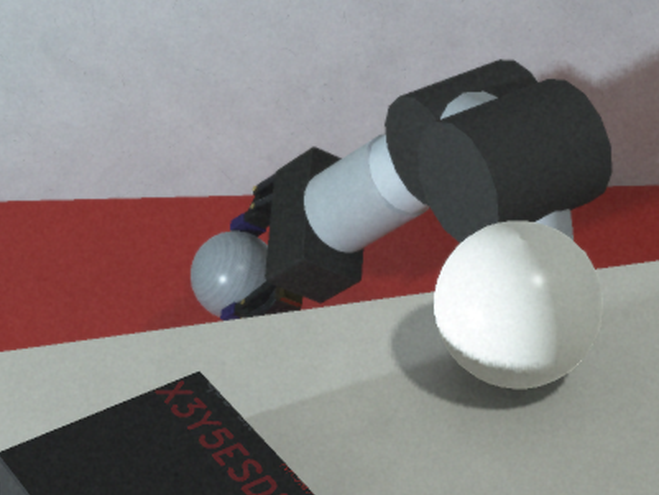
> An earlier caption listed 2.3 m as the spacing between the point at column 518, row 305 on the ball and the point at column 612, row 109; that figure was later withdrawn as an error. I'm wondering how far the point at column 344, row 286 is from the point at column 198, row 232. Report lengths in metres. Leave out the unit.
0.377
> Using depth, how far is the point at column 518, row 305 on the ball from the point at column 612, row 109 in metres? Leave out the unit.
1.168
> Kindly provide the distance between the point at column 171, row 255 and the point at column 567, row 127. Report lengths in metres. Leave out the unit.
0.679
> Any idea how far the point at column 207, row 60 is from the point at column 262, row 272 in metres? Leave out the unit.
0.304
